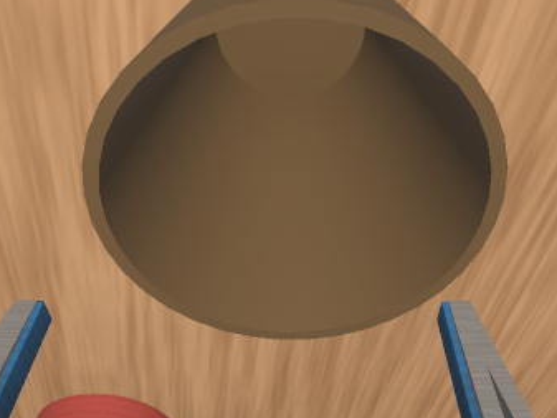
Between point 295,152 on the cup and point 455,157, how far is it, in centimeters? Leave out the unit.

6.8

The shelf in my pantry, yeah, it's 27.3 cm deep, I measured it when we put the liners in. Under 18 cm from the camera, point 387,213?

Yes

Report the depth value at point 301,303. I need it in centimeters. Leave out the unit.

13.5

